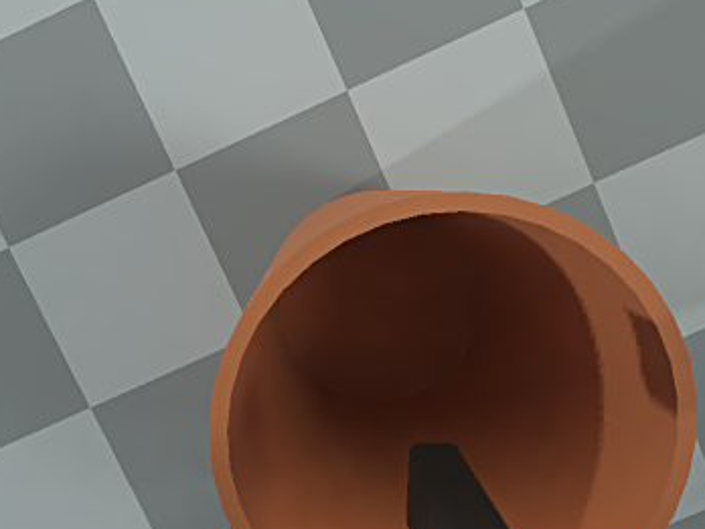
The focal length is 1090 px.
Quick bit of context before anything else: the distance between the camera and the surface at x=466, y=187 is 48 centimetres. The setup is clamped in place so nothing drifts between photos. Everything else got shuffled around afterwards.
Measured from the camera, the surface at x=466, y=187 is 48 centimetres away.
